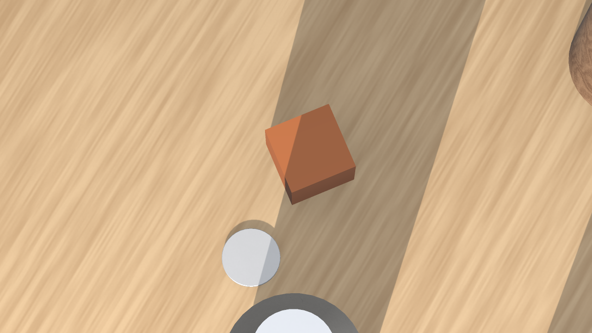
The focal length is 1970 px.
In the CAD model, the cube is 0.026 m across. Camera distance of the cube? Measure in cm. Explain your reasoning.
Actual span = 2.6 cm, as given
Opposite edges: (276, 168), (344, 140)
Span in pixels = √((344 - 276)² + (168 - 140)²) = 74 px
Distance = focal length · actual span / span in pixels = 1970 · 2.6 / 74 = 69.2 cm
